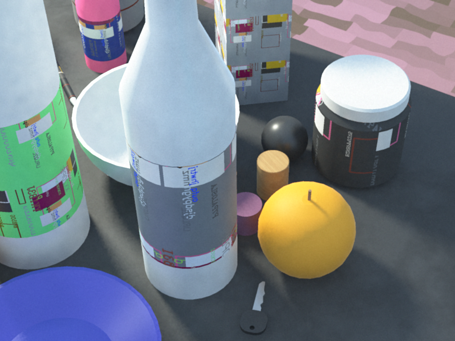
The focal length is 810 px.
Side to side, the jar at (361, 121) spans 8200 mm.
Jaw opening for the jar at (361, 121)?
About 79 mm, going by the photo. Is 8200 mm a typo?

